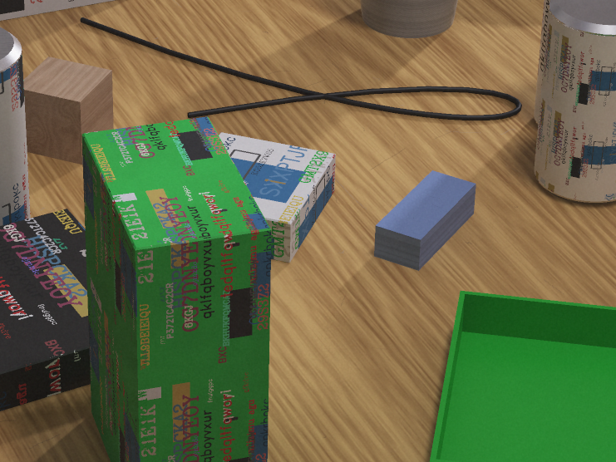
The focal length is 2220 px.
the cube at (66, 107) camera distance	135 cm
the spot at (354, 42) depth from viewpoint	151 cm
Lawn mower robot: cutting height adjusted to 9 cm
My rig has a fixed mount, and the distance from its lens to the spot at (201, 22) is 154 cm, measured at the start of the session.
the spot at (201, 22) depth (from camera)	154 cm
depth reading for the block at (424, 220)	129 cm
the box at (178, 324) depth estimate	101 cm
